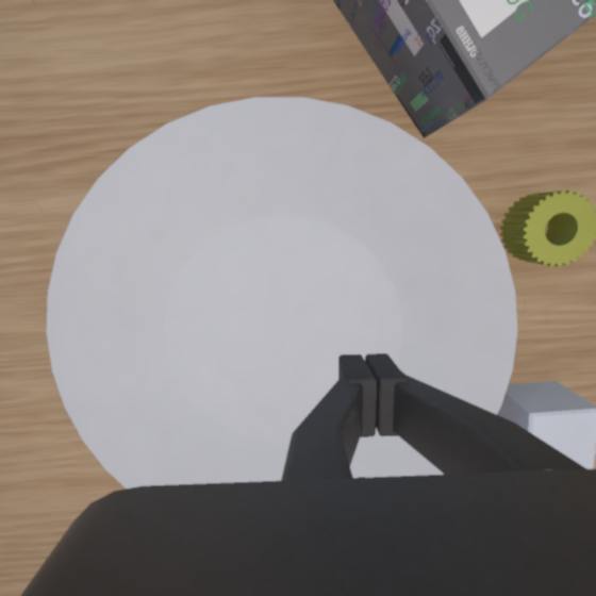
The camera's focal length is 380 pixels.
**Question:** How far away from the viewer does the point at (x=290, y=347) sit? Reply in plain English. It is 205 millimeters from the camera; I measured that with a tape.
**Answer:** The point at (x=290, y=347) has a depth from the camera of 205 millimeters.

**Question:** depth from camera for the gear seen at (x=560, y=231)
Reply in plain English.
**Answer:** Along the camera's viewing axis, the gear seen at (x=560, y=231) is 186 millimeters out.

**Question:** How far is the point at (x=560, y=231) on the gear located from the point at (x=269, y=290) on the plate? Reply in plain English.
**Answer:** The distance from the point at (x=560, y=231) on the gear to the point at (x=269, y=290) on the plate is 148 millimeters.

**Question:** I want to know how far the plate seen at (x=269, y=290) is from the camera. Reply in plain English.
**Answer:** The plate seen at (x=269, y=290) has a depth from the camera of 198 millimeters.

